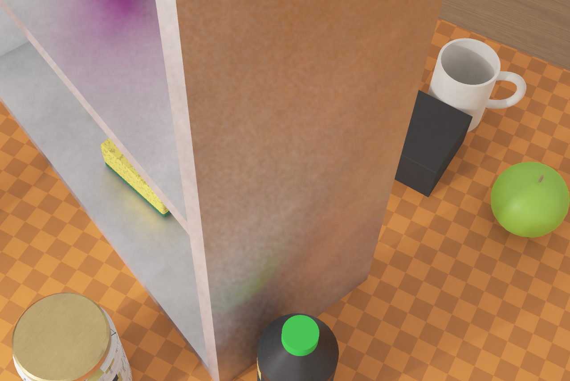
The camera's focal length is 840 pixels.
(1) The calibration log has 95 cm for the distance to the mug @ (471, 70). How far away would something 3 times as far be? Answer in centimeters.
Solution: 285
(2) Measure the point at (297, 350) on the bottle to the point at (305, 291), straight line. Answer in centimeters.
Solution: 9.1
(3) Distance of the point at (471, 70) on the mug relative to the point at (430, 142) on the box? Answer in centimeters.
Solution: 12.1
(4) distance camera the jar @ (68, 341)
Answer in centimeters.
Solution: 68.2
